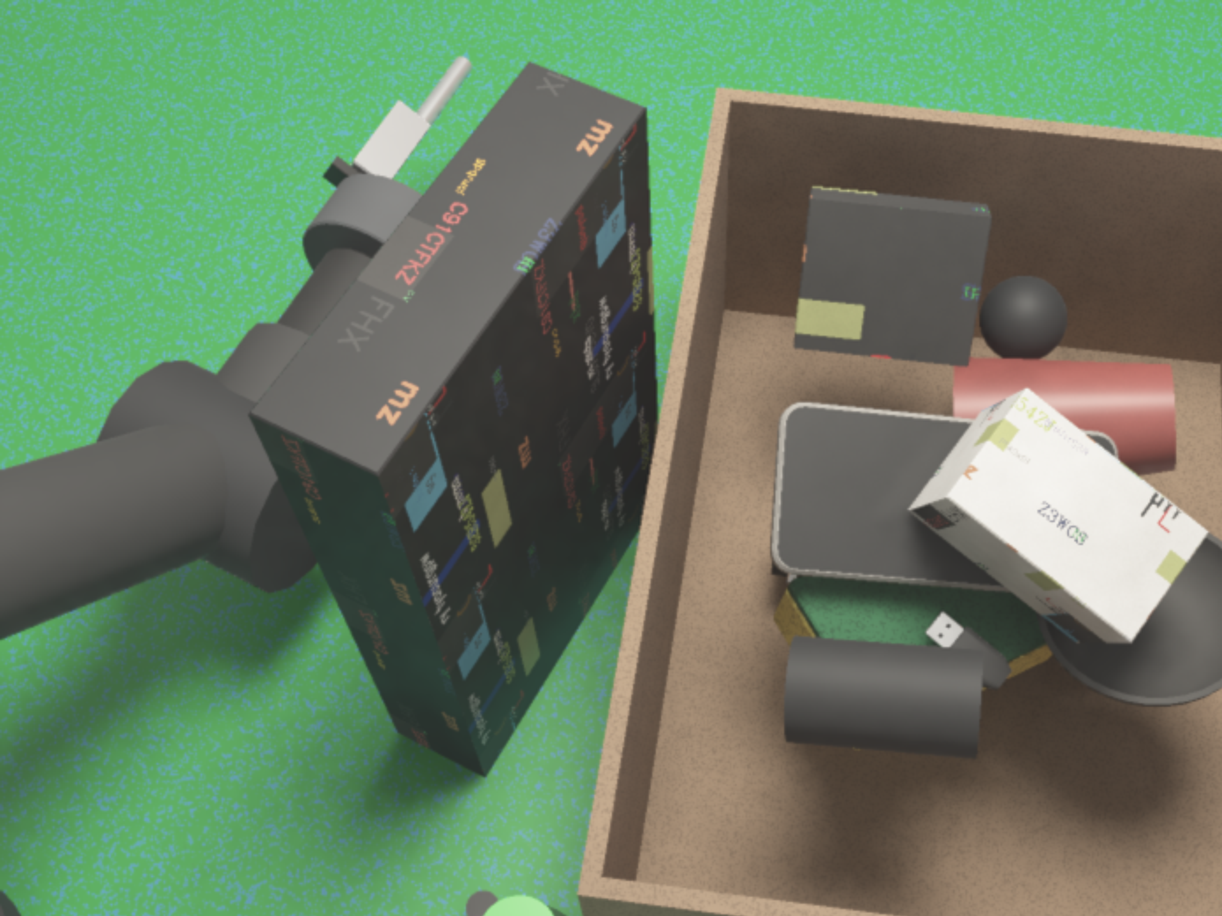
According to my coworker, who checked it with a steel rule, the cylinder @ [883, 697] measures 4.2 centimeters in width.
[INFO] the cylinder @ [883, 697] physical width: 4.2 centimeters.
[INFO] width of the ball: 4.1 centimeters.
